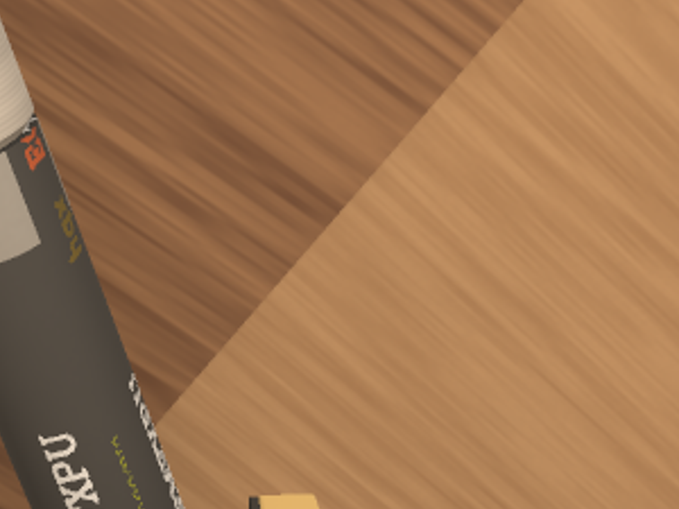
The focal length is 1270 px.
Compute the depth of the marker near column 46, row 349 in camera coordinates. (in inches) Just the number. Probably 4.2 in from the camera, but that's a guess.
4.5
